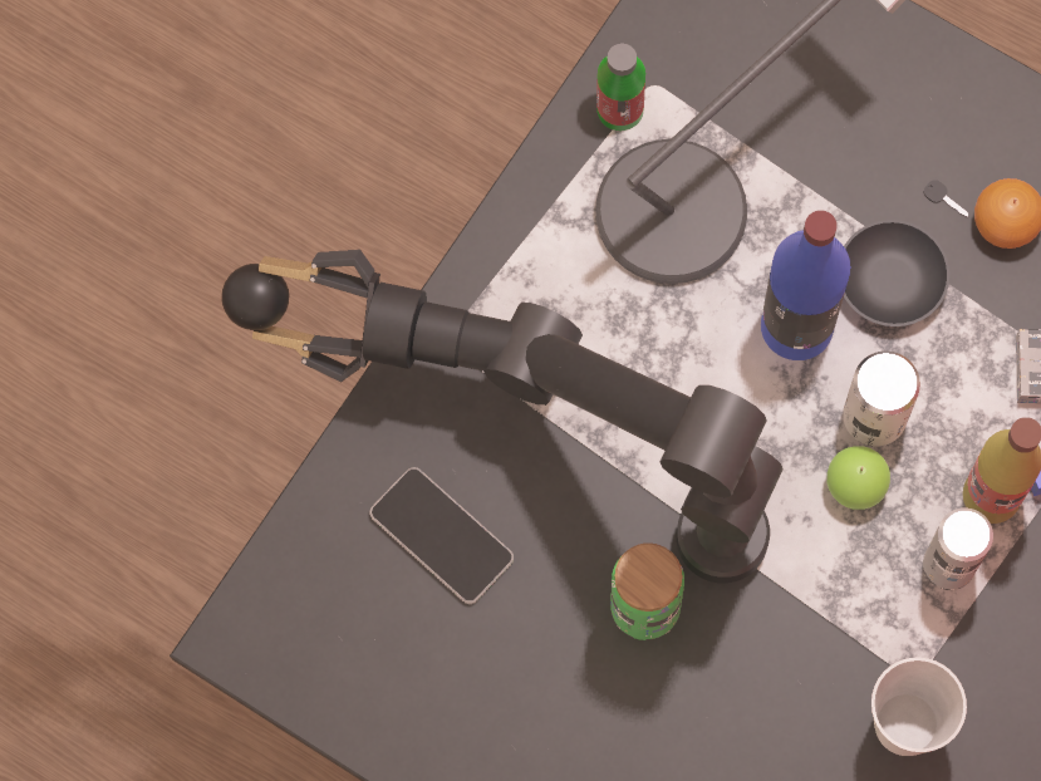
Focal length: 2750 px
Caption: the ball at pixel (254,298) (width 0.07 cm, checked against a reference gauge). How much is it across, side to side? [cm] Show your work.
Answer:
0.07 cm can't be right, so I'll go by the picture.
Distance ≈ 271.2 cm
Endpoints: (224, 282), (283, 313)
Span in the image = √((283 - 224)² + (313 - 282)²) = 67 px
True span = distance · span in the image / focal length = 271.2 · 67 / 2750 = 6.6 cm
